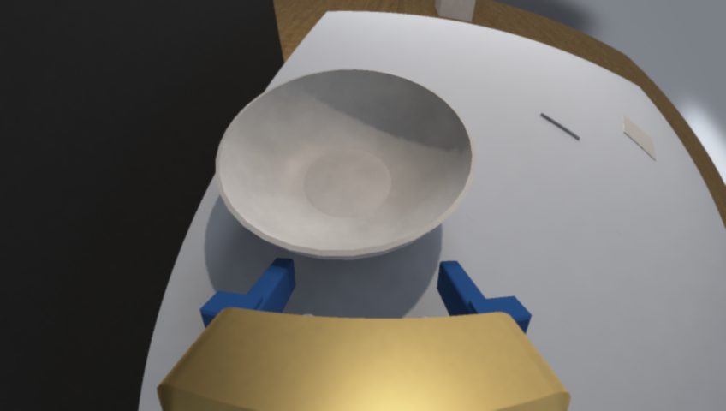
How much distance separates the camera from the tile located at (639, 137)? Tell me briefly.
It's about 28.2 centimeters away.

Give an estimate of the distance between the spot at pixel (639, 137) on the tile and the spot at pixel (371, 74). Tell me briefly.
Close to 47.1 centimeters.

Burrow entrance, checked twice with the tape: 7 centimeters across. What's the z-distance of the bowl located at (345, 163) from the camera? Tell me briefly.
About 22.8 centimeters from the camera.

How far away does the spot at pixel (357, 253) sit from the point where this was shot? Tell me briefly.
Roughly 12.6 centimeters.

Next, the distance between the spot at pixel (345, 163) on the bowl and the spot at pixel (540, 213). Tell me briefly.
roughly 17.8 centimeters

